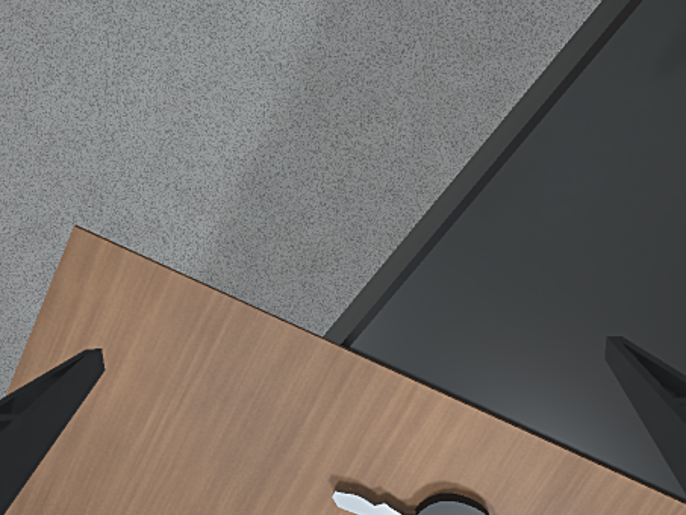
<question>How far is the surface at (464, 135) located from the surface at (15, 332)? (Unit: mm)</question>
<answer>865 millimetres</answer>
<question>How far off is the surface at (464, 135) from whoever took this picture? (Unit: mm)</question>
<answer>1064 millimetres</answer>
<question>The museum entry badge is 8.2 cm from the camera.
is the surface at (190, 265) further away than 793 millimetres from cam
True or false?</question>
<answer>true</answer>
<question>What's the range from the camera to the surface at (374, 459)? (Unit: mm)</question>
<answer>199 millimetres</answer>
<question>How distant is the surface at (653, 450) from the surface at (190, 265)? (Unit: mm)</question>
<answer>1033 millimetres</answer>
